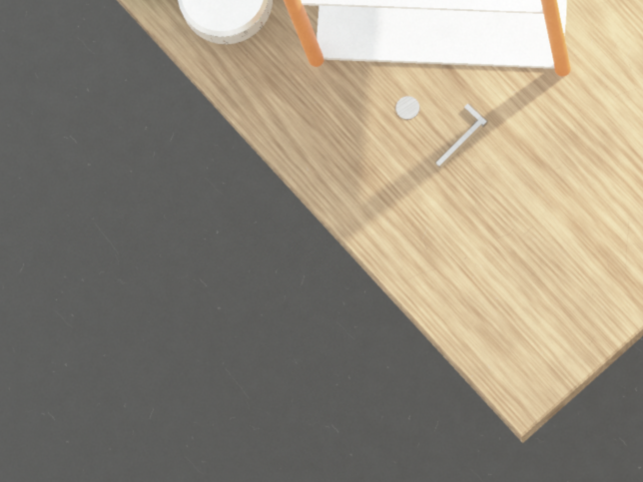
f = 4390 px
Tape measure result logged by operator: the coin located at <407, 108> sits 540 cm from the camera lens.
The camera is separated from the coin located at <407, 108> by 540 cm.
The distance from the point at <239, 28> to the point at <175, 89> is 109 cm.
